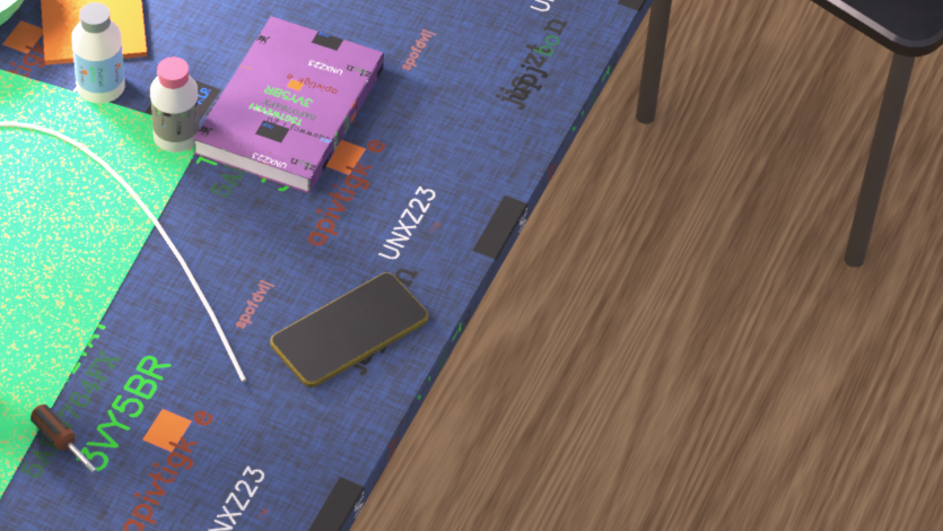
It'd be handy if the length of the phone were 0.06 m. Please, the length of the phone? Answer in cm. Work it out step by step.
Distance ≈ 246.1 cm
Edges: (287, 365), (410, 294)
Apparent size = √((410 − 287)² + (365 − 294)²) = 142 px
Focal length ≈ 2650 px
Real size = distance × apparent size ÷ focal length = 246.1 × 142 ÷ 2650 = 13.2 cm
